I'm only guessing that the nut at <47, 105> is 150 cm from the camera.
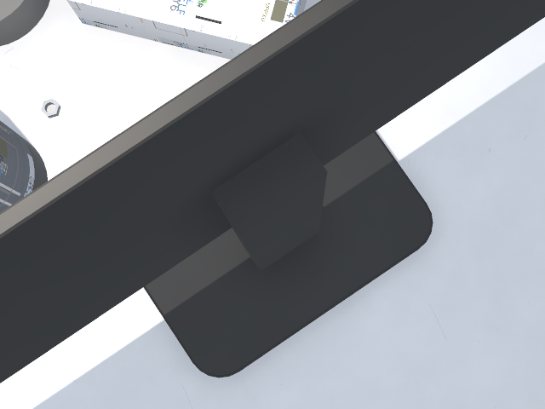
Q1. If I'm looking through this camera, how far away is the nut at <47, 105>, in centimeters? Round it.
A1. 80 cm

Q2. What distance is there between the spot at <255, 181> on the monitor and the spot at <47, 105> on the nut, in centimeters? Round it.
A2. 35 cm

